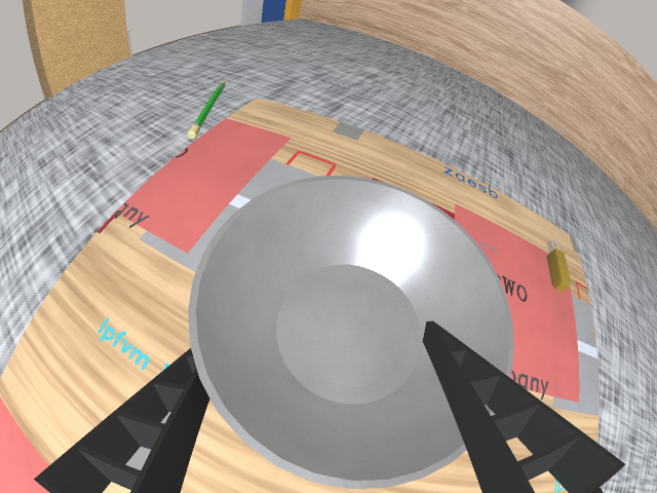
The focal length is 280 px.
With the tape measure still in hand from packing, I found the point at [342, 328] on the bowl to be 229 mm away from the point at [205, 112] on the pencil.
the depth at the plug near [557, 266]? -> 181 mm.
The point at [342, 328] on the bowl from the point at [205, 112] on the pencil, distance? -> 229 mm.
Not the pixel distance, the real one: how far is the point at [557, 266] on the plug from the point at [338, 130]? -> 237 mm.
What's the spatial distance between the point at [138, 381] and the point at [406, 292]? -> 149 mm.
